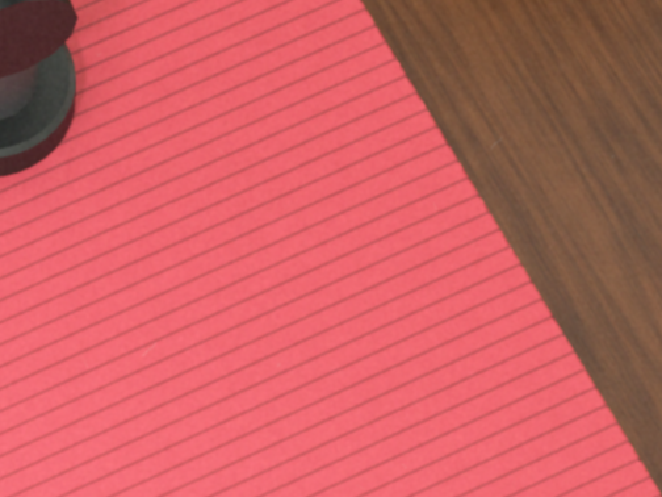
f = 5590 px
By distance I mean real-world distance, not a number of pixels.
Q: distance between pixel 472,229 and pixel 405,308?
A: 7 cm
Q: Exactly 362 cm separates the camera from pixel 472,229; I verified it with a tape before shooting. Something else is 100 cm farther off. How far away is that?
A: 462 cm
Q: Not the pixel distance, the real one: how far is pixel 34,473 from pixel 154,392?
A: 10 cm
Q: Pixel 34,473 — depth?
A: 353 cm
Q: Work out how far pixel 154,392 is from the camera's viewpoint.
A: 356 cm
